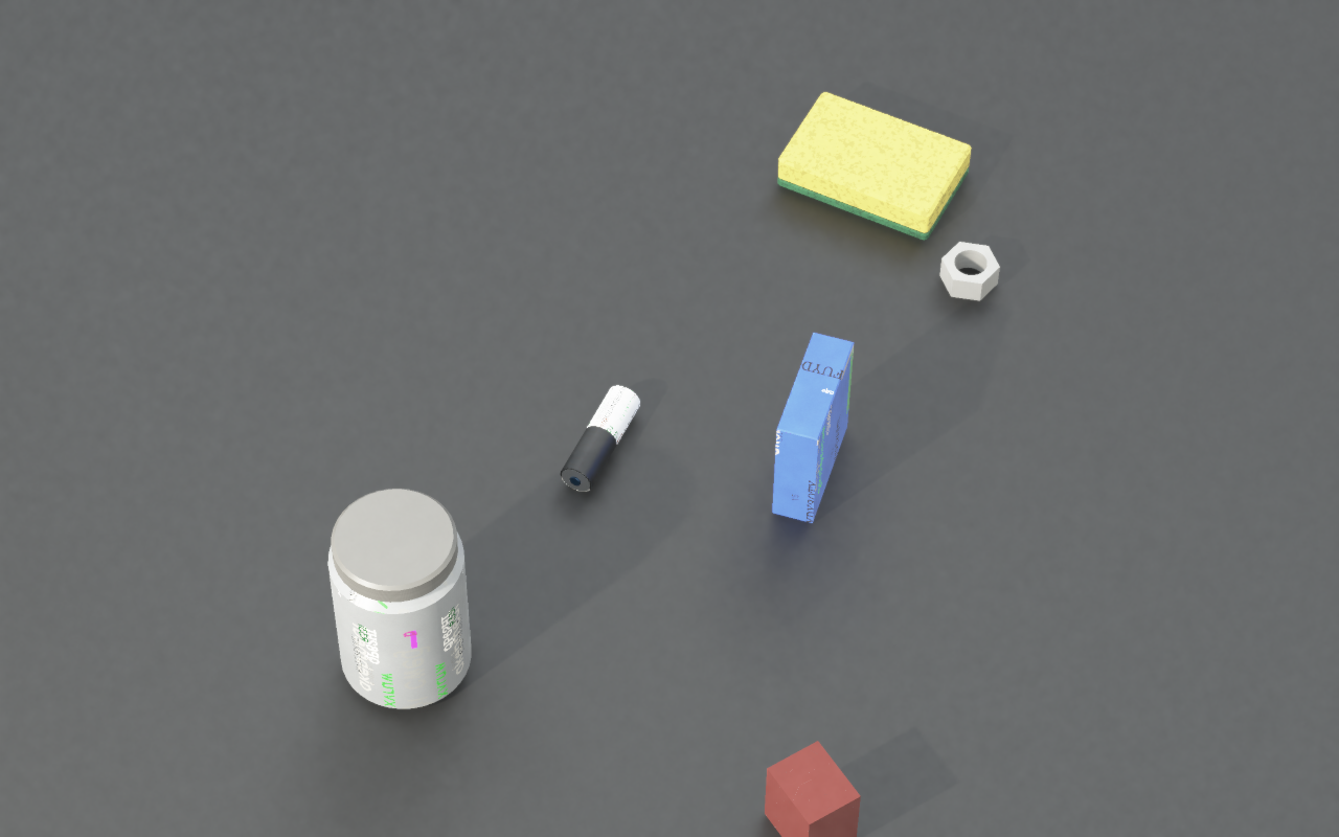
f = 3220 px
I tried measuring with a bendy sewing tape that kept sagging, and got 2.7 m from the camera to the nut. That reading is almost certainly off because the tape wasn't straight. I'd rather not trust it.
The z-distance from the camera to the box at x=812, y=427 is 1.87 m.
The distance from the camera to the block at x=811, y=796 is 1.76 m.
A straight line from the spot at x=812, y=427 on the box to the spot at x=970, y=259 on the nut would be 0.23 m long.
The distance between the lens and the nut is 2.04 m.
